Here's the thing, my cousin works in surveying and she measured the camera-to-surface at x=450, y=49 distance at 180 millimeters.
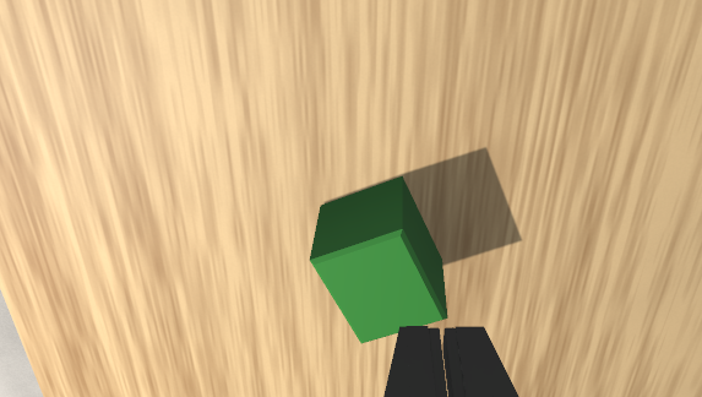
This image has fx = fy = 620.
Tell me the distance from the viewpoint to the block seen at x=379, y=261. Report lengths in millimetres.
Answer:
182
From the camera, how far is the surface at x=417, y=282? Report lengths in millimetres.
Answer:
186
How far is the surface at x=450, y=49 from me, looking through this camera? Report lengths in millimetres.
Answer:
180
